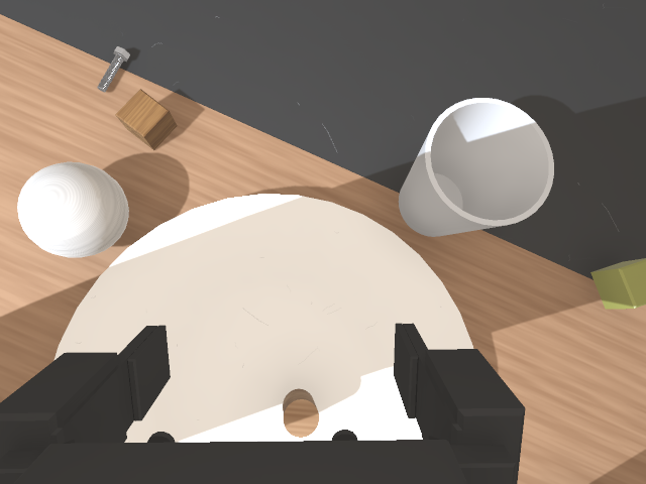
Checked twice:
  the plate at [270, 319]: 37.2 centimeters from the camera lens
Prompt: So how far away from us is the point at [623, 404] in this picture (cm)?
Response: 39.7 centimeters

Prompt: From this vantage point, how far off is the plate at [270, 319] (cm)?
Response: 37.2 centimeters

